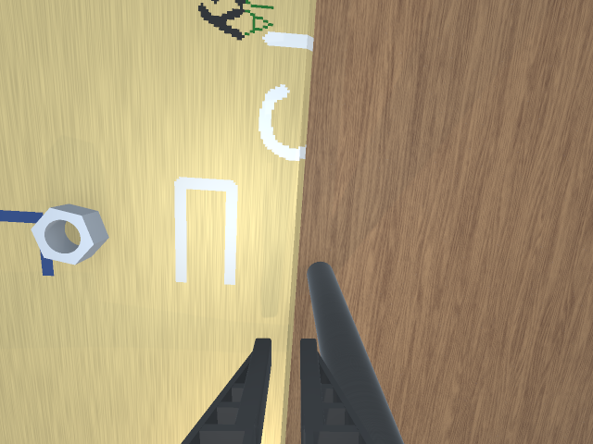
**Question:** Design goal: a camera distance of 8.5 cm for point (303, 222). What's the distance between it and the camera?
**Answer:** 99.5 cm.

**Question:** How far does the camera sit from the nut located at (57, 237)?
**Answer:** 9.7 cm.

